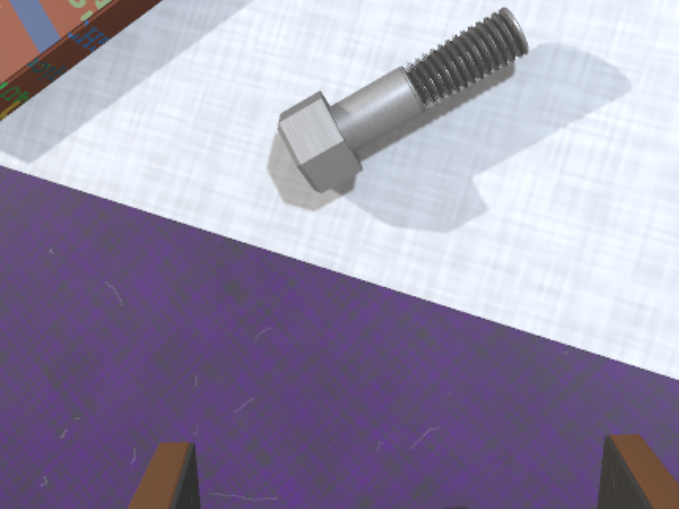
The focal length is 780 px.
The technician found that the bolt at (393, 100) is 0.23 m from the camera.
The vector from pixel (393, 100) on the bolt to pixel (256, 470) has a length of 0.123 m.
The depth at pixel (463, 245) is 0.242 m.
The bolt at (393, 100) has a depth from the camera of 0.23 m.
